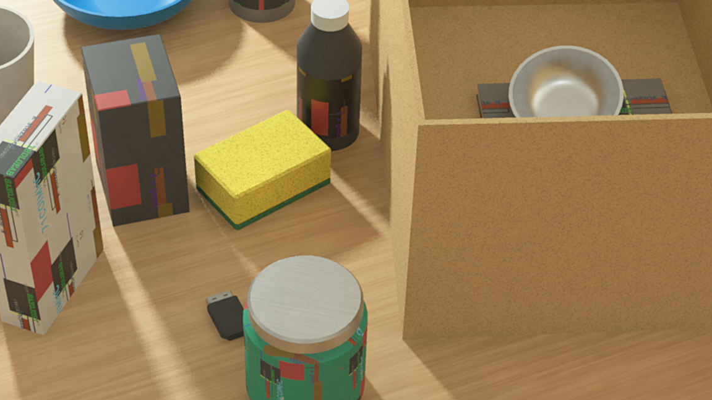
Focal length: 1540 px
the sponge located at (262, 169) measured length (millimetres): 105
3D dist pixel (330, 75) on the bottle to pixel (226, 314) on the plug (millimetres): 218
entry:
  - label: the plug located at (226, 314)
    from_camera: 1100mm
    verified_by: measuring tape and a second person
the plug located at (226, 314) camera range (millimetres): 1100
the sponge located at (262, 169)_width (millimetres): 67
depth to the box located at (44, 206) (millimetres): 1032
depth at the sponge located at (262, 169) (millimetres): 1163
